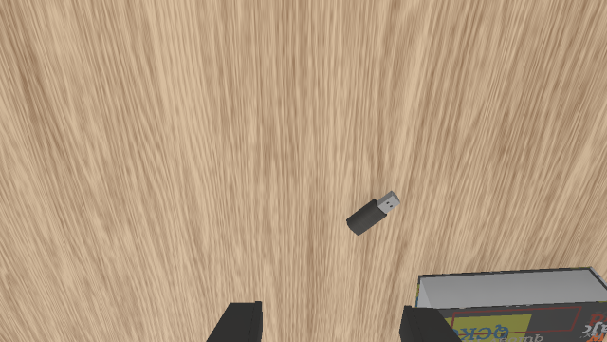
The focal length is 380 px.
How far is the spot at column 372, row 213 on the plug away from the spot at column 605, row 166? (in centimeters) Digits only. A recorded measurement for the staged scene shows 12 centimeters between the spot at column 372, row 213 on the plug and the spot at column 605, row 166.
12

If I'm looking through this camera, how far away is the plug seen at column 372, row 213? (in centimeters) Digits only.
19.8

